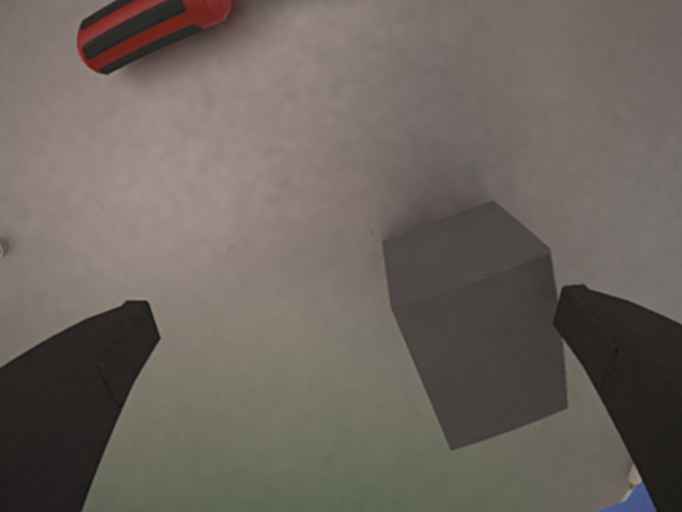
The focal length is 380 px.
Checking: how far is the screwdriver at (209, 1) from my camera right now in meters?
0.094 m
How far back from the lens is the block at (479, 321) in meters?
0.097 m
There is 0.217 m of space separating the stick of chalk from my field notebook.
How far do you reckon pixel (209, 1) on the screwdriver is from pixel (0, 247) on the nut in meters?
0.167 m
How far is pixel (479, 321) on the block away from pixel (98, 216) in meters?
0.155 m
